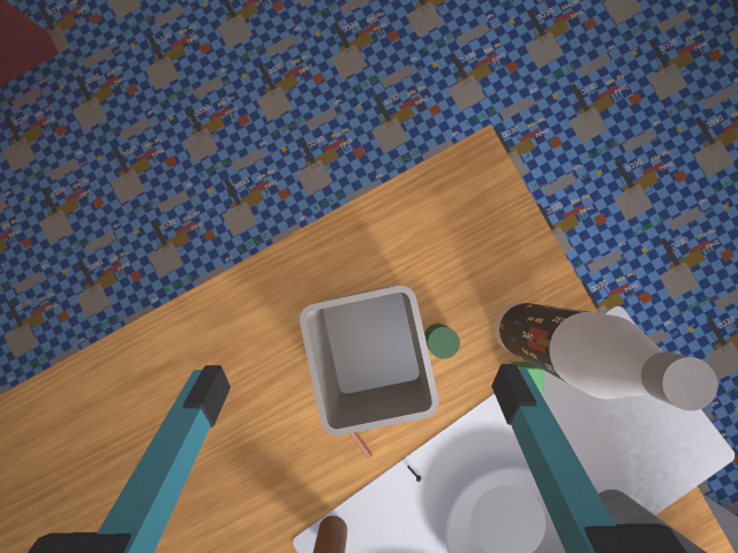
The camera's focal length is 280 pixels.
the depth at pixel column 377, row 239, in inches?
14
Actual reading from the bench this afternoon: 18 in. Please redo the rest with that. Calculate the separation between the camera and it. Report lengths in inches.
18
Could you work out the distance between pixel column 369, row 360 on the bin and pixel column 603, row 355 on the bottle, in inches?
11.6
